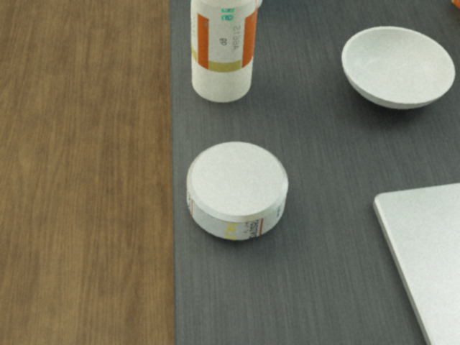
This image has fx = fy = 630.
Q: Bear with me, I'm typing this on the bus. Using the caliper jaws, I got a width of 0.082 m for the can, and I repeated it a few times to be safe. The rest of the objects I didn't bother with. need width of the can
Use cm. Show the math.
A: Real span: about 8.2 cm (as stated)
There's nothing to calculate: the width is 8.2 cm.
